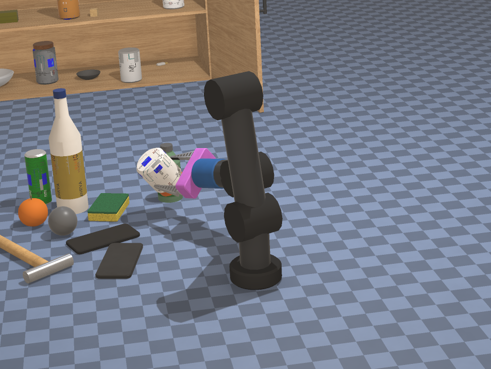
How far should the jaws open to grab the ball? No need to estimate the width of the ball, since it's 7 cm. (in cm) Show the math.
True size ≈ 7.0 cm (as stated)
So the width is 7.0 cm.
